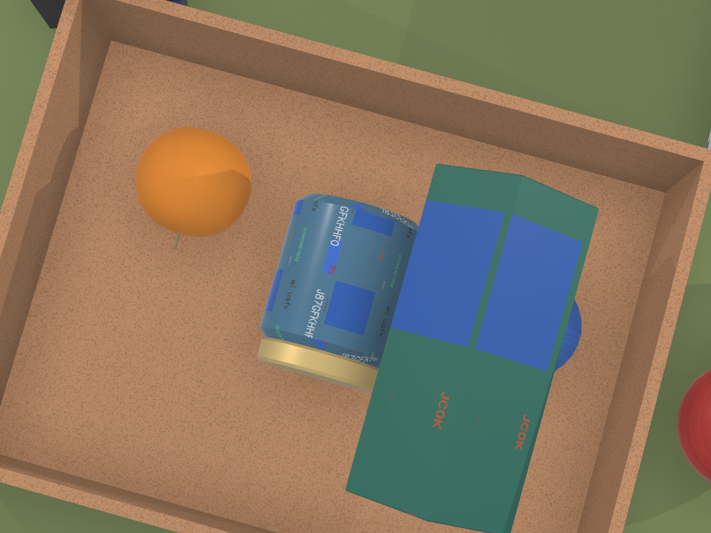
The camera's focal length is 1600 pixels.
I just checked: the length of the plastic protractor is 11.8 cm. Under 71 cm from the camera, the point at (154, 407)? no
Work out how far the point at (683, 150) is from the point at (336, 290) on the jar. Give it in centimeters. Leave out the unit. 22.3
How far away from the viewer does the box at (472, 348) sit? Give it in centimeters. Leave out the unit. 90.5
